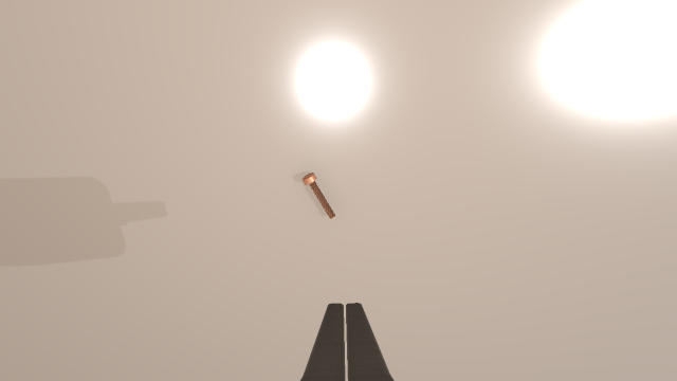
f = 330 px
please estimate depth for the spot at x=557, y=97 0.215 m
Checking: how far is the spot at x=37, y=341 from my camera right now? 0.294 m
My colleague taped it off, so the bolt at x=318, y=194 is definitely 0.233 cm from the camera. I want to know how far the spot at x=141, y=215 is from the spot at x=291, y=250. 0.114 m
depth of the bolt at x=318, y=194 It looks closer to 0.233 m, so I'd double-check that 0.233 cm.
